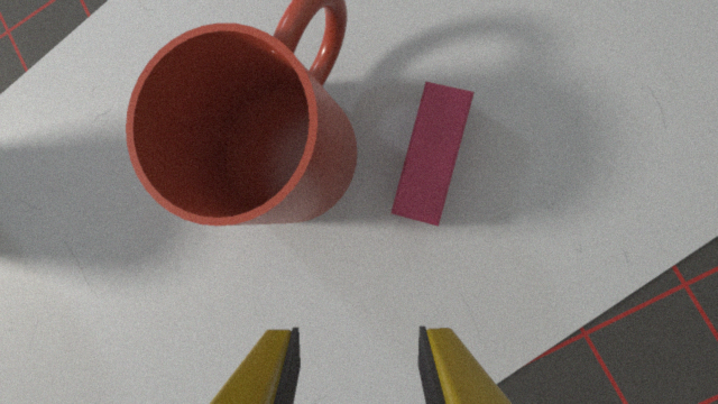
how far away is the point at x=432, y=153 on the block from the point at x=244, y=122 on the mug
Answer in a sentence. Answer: I get 4.1 in.
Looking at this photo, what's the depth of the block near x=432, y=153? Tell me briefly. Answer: Around 8.6 in.
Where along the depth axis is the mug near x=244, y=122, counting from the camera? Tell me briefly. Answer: 10.1 in or so.
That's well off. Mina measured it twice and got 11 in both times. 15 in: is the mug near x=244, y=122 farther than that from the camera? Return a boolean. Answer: False
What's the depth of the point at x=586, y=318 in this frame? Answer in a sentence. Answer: It's 9.8 in away.
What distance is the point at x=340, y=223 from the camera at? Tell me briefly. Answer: Depth: 10.7 in.
